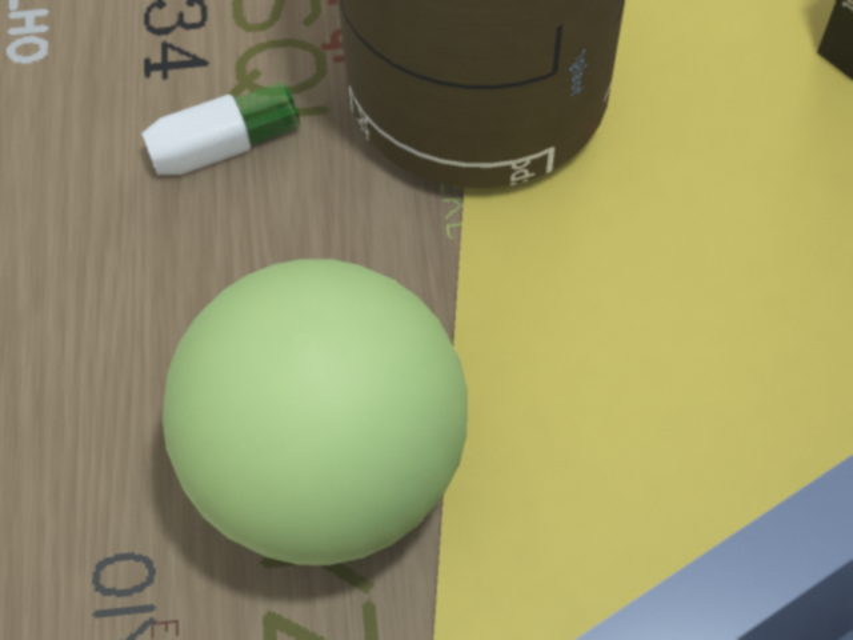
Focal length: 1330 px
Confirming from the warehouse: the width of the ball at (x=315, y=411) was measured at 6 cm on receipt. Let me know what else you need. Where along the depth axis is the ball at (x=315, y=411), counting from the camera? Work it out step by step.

Real size = 6.0 cm (your figure)
Opposite edges: (163, 412), (467, 412)
Size in the image = 467 - 163 = 304 px
Depth = focal length × real size / size in the image = 1330 × 6.0 / 304 = 26.2 cm
